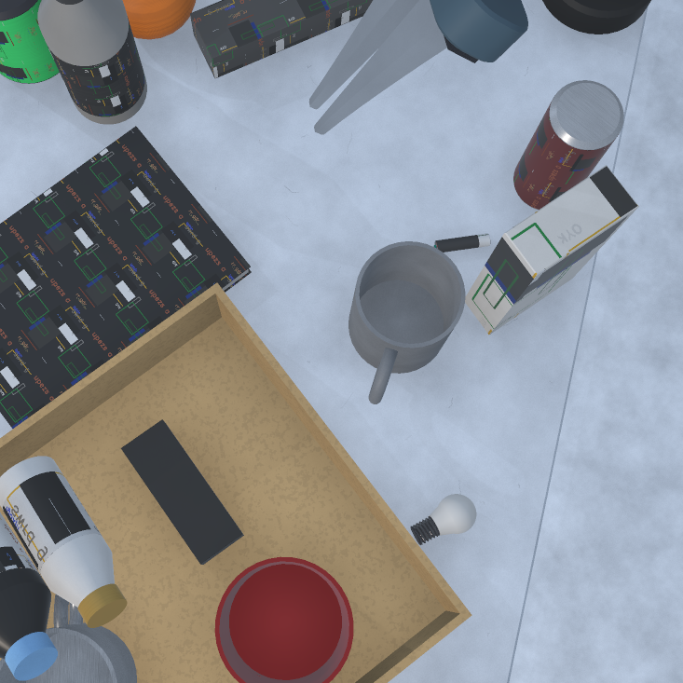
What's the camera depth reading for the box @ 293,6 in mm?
Around 872 mm.
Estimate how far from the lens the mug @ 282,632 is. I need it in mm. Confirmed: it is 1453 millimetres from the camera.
1453 mm.
